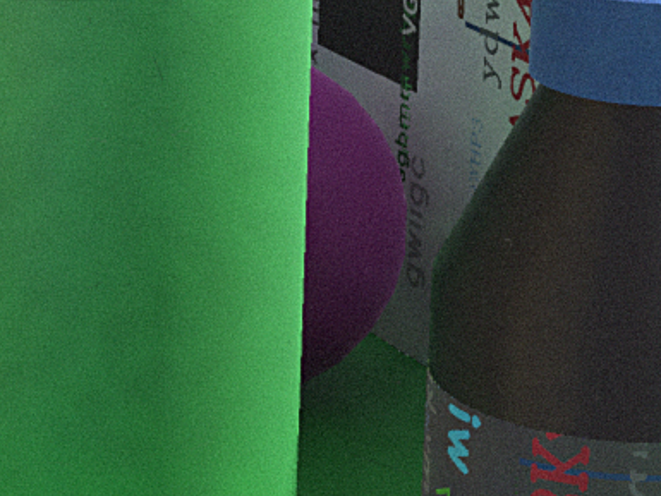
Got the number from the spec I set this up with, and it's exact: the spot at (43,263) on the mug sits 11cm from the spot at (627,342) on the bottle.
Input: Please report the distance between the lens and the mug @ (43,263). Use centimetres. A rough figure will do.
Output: 46cm
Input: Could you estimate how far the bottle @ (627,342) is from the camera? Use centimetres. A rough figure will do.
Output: 37cm
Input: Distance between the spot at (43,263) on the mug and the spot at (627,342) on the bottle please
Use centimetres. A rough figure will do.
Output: 11cm
